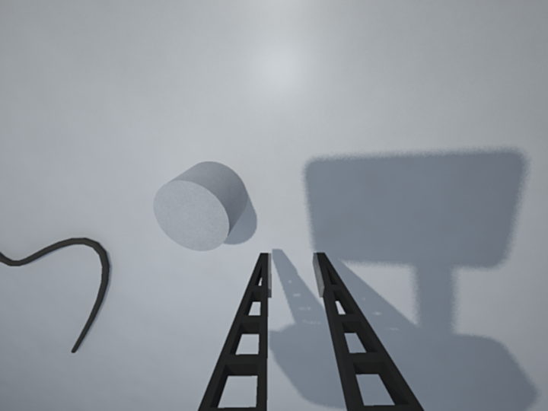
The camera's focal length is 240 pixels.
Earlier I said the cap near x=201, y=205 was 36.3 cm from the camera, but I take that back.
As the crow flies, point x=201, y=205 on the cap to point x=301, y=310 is 9.7 cm.
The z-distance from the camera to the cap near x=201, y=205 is 9.9 cm.
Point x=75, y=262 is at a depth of 17.8 cm.
